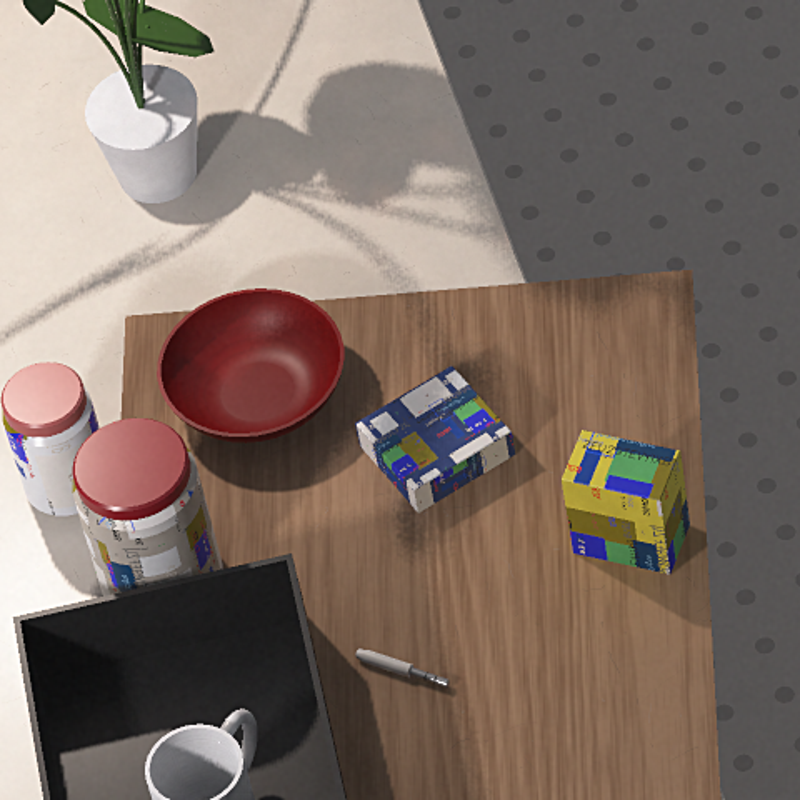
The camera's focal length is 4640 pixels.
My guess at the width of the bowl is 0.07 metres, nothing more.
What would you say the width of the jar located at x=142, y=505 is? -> 0.09 metres.
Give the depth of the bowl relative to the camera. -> 3.45 metres.
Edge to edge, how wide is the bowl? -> 0.14 metres.
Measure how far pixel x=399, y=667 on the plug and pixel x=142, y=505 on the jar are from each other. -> 0.22 metres.
